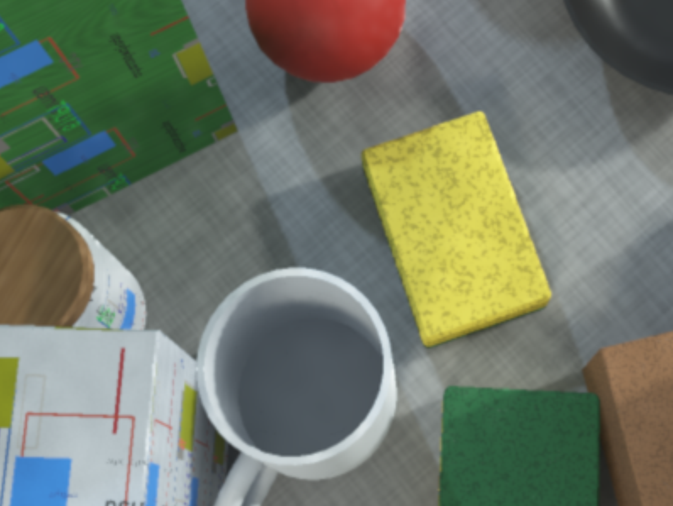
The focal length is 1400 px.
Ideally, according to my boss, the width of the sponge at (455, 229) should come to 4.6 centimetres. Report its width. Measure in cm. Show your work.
Distance ≈ 66.1 cm
Edges: (390, 250), (518, 207)
Span in the image = √((518 - 390)² + (250 - 207)²) = 135 px
Real span = distance × span in the image / focal length = 66.1 × 135 / 1400 = 6.4 cm
